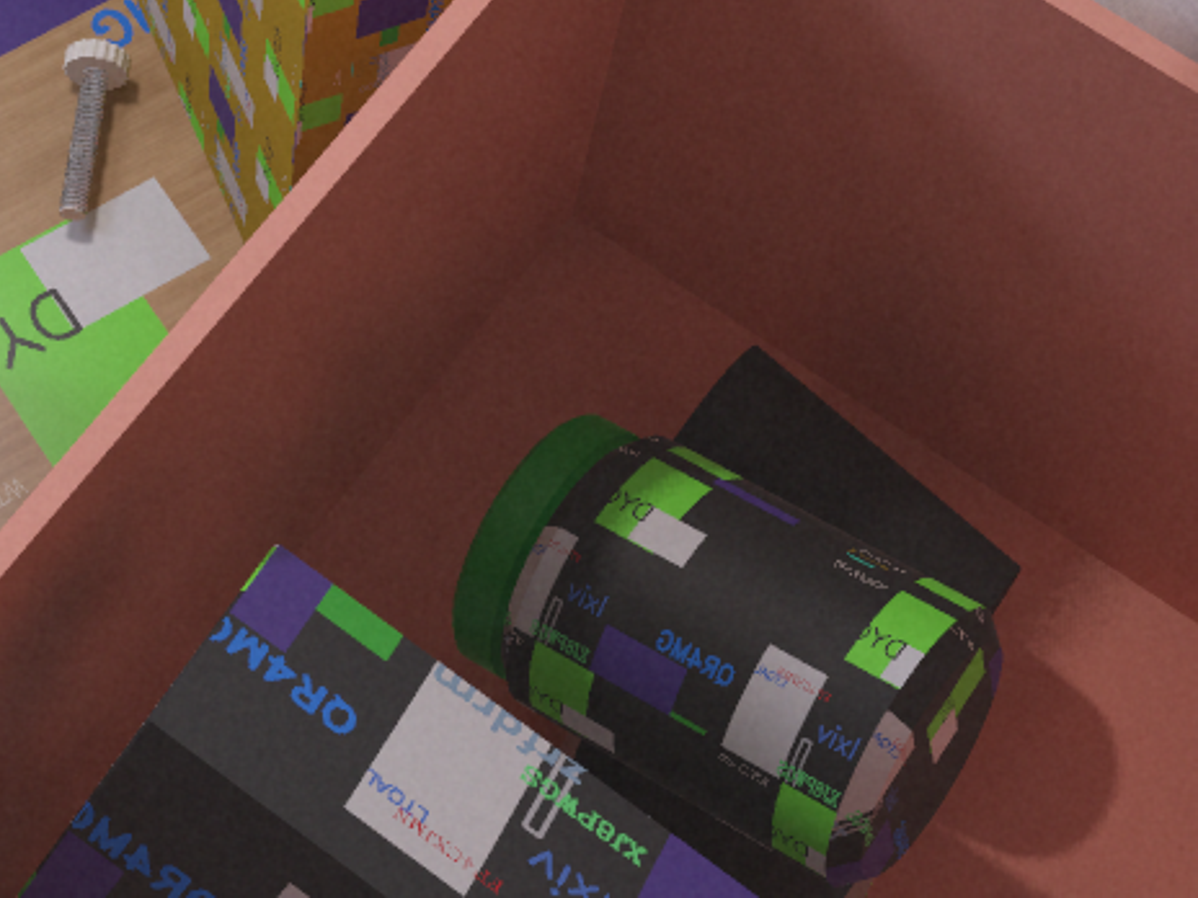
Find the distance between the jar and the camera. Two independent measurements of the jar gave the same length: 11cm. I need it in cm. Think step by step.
Actual span = 11.0 cm (from the question)
Edges: (483, 517), (958, 773)
Apparent span = sqrt((958 - 483)^2 + (773 - 517)^2) = 540 px
Focal length ≈ 3590 px
Depth = focal length * actual span / apparent span = 3590 * 11.0 / 540 = 73.1 cm
